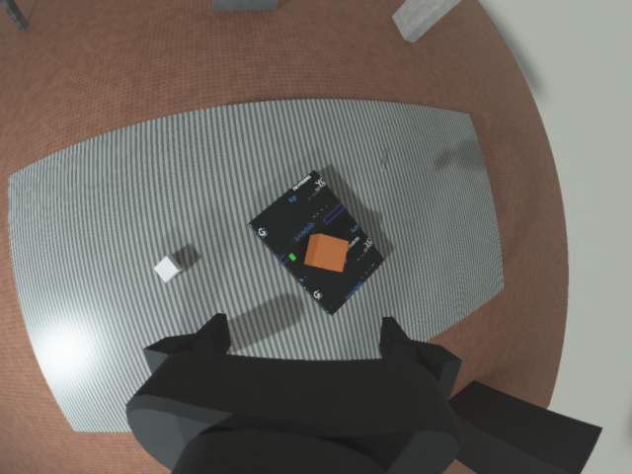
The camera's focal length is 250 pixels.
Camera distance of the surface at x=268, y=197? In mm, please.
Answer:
419
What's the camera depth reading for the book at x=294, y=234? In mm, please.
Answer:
399
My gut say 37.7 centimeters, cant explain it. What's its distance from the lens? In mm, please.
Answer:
399
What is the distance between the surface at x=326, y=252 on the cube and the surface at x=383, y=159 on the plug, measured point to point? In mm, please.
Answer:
255
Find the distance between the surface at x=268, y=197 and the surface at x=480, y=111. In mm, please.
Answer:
2466
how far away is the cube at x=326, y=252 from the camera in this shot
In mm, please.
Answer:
364
